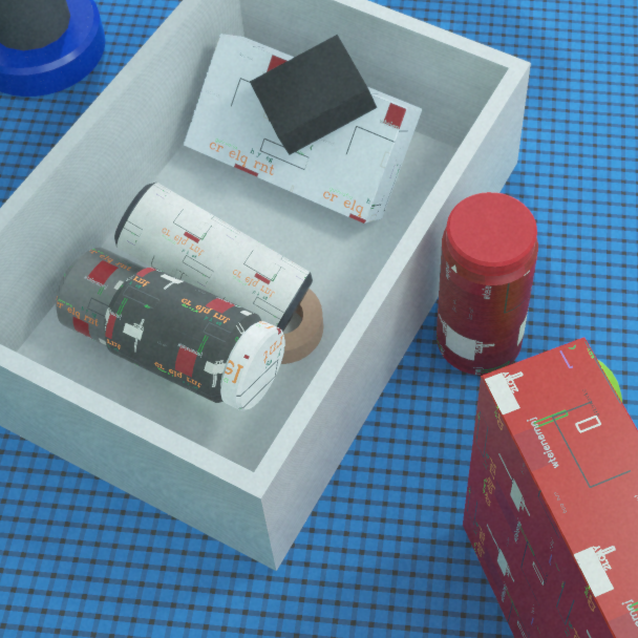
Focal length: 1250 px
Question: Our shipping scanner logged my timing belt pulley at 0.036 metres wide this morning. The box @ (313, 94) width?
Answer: Around 0.073 metres across.

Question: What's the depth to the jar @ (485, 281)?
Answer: Maybe 0.796 metres.

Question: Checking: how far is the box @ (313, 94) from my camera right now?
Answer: It's about 0.91 metres away.

